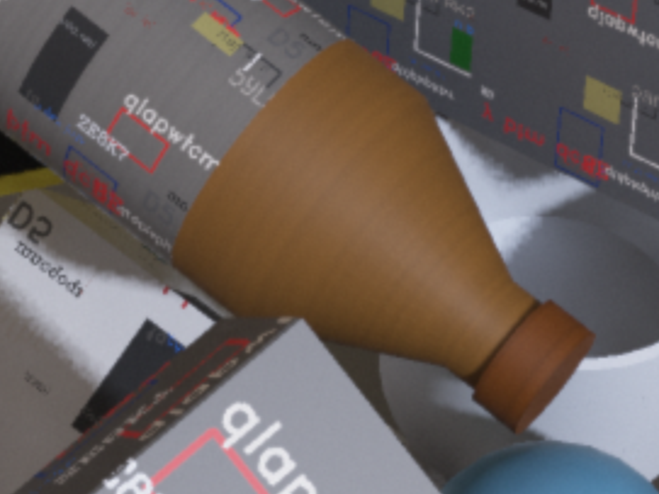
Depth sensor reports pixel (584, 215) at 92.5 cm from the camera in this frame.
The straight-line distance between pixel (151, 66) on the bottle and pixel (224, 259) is 3.6 cm.
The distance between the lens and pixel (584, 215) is 92.5 cm.
